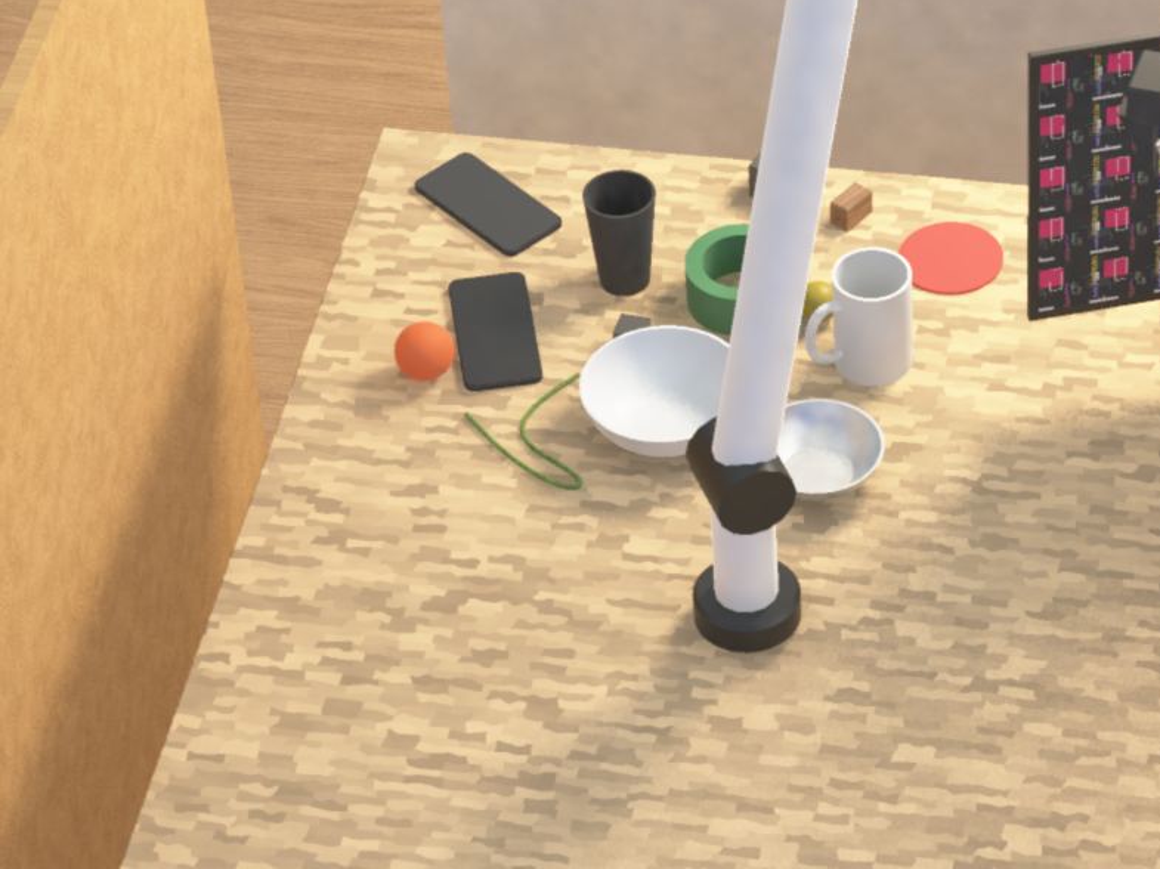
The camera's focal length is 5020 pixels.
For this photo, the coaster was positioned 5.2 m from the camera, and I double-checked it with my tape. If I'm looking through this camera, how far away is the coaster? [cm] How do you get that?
Depth = 520.0 cm (your figure)
So the depth is 520.0 cm.
